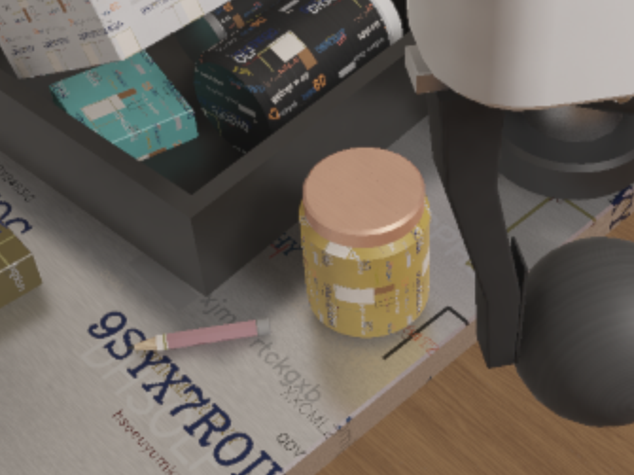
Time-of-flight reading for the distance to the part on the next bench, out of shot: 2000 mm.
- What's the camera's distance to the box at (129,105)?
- 852 mm
